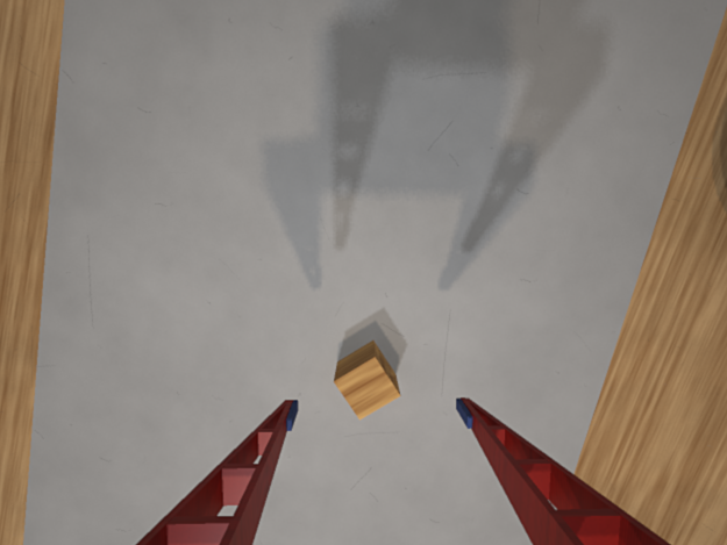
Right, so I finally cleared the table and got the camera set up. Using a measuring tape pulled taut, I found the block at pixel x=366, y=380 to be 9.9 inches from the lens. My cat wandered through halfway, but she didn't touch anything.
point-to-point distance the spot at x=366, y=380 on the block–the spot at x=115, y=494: 10.3 inches.
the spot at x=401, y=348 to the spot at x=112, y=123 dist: 11.3 inches.
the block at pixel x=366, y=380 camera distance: 9.9 inches.
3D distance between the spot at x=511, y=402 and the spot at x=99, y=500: 14.8 inches.
